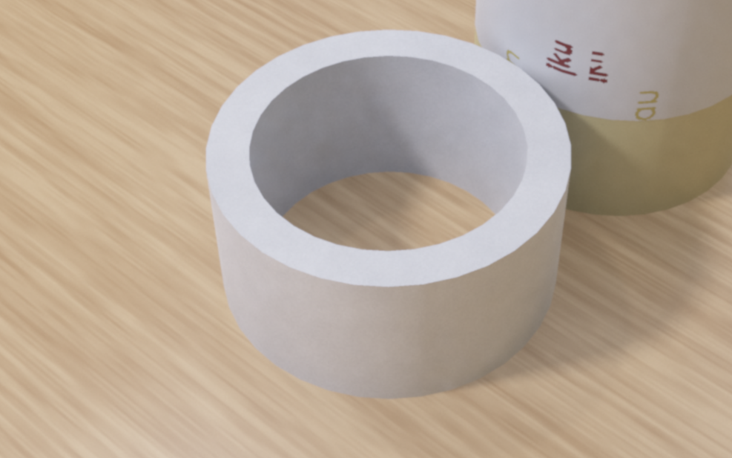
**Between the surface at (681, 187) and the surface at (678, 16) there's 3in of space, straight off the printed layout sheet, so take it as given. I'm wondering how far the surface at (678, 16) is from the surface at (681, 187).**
3in

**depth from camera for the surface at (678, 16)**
15.3in

